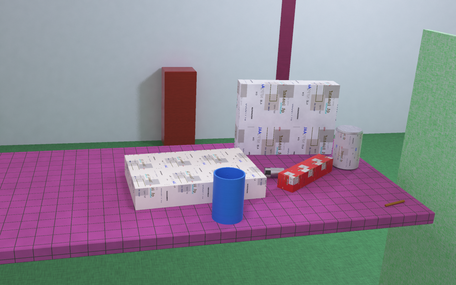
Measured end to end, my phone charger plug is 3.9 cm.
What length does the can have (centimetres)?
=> That's around 12 cm.
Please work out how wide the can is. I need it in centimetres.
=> I'd estimate 7 cm.
